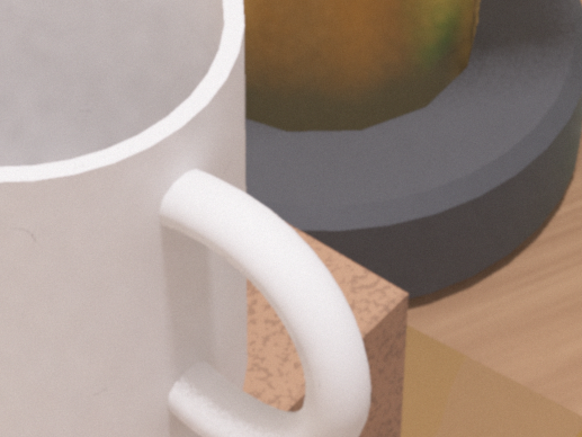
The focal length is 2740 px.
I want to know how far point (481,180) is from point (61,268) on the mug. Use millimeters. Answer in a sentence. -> Measured in 3D, the distance from point (61,268) on the mug to point (481,180) is 231 mm.
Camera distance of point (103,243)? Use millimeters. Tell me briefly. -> Point (103,243) is at a depth of 411 mm.
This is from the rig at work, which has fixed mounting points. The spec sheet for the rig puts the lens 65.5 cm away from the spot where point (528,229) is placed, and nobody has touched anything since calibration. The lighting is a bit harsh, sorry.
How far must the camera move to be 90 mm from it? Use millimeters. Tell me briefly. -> That comes to 565 mm.
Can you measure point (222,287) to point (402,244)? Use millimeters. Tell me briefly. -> Going straight from point (222,287) to point (402,244) covers 189 mm.
